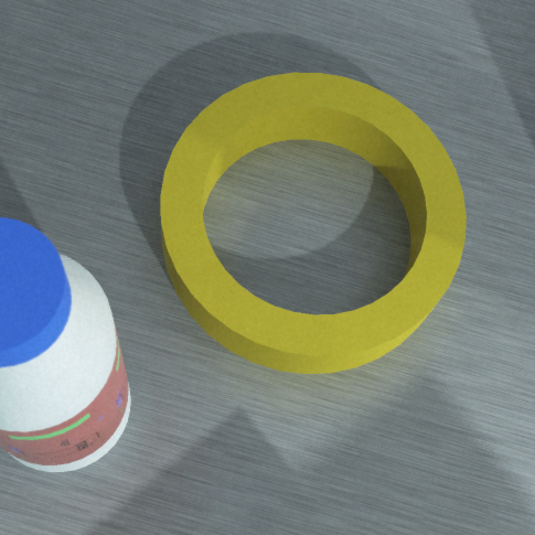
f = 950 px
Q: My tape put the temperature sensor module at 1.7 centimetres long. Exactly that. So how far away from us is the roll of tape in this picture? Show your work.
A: Real size ~ 10.2 cm
Edges: (161, 223), (466, 223)
Size in pixels = 466 - 161 = 305 px
Distance from the camera = focal length * real size / size in pixels = 950 * 10.2 / 305 = 31.8 cm
